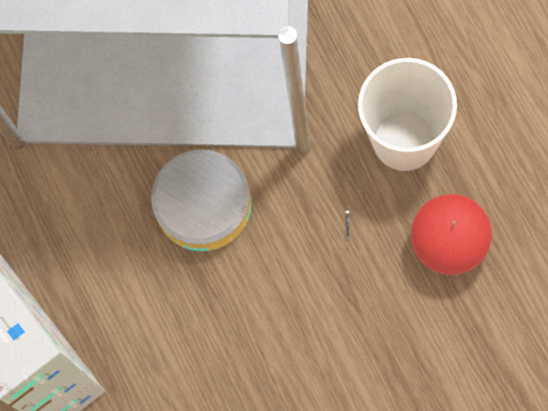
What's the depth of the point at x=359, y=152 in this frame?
About 1.4 m.
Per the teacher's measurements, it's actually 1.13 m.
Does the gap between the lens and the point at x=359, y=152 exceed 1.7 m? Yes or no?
No.
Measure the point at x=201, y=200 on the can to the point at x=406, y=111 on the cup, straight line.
I get 0.16 m.
